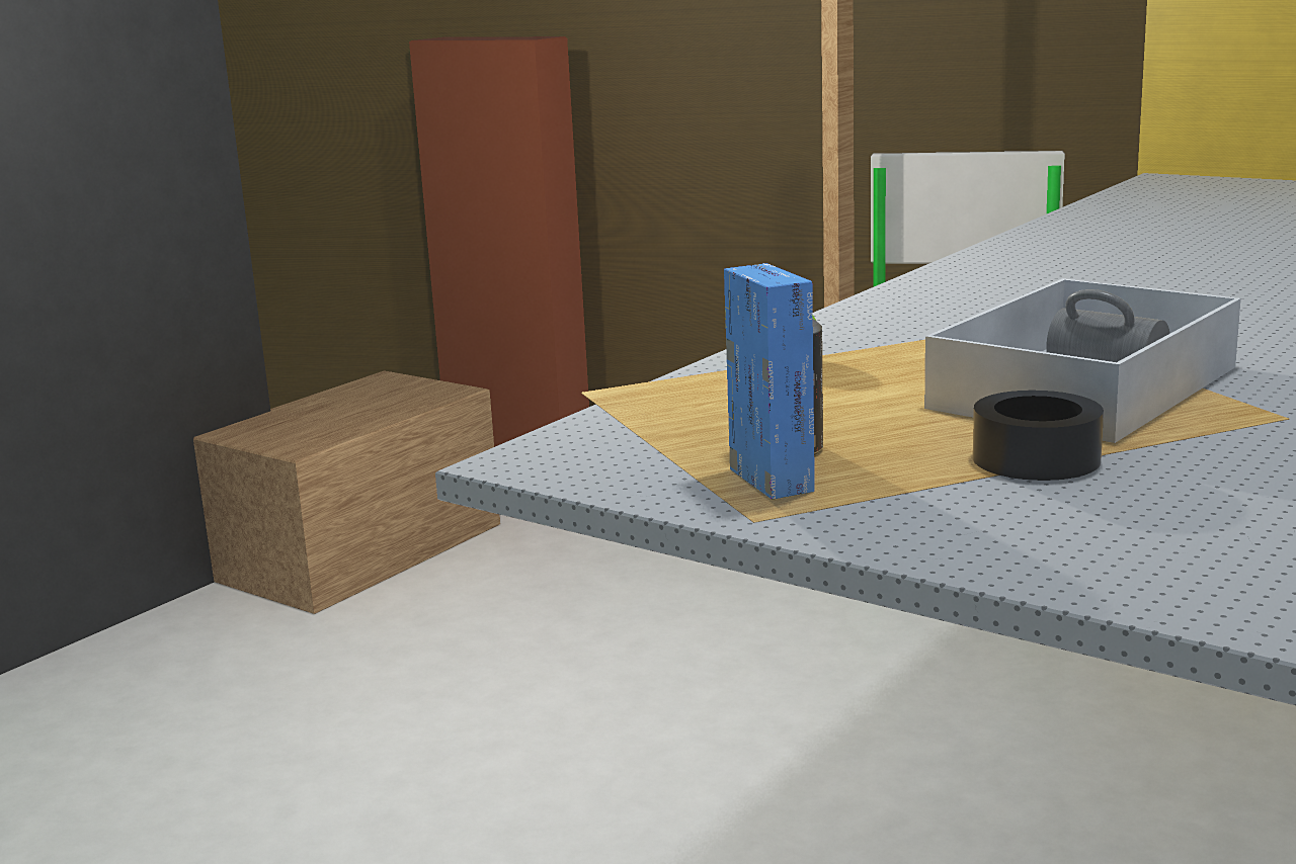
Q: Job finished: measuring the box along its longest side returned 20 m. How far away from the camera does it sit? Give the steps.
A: 20 m can't be right, so I'll go by the picture.
Physical span ≈ 19.9 cm
Edge pixels: (767, 264), (774, 498)
Span in the image = √((774 − 767)² + (498 − 264)²) = 234 px
Focal length ≈ 1500 px
Distance = focal length × physical span ÷ span in the image = 1500 × 19.9 ÷ 234 = 127.6 cm
